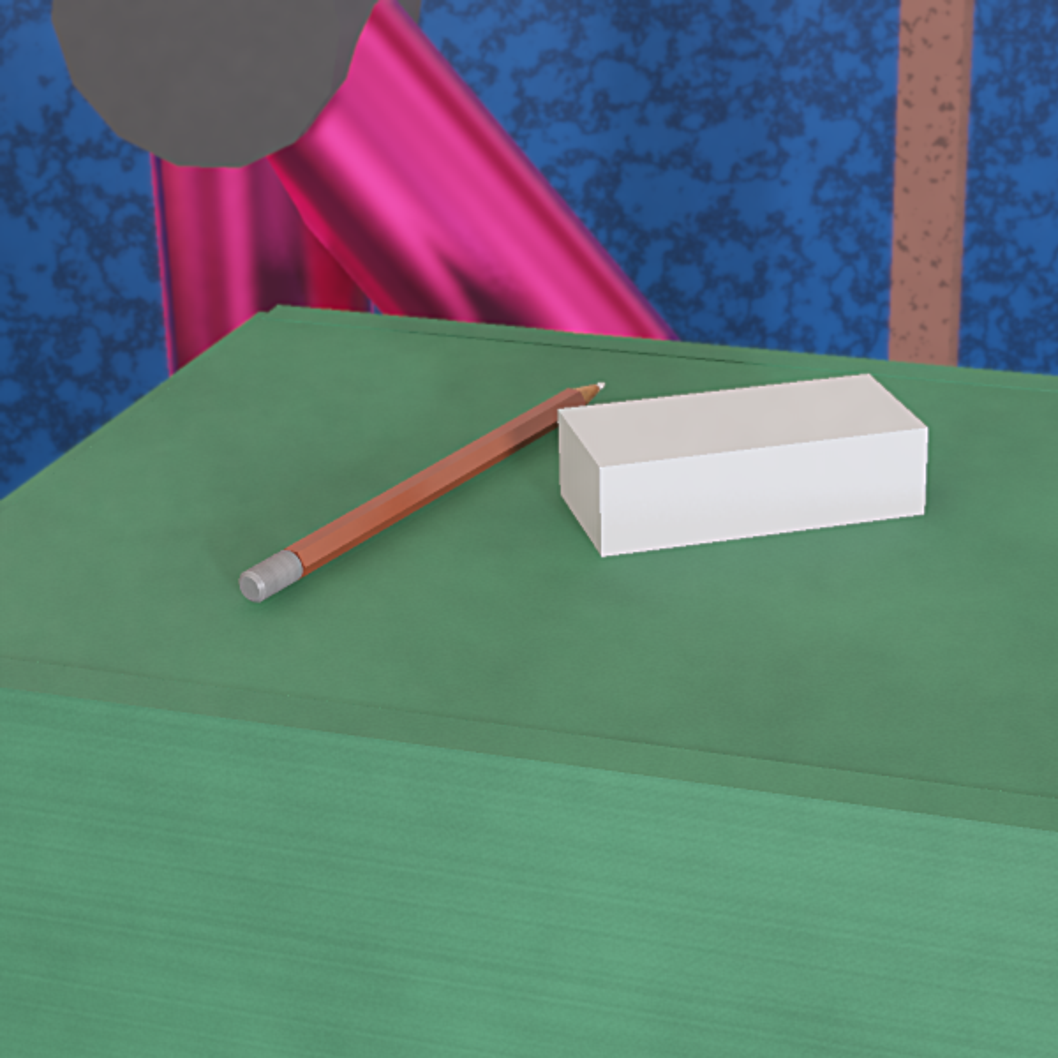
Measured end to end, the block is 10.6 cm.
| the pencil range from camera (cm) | 66.7 |
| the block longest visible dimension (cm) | 10.6 |
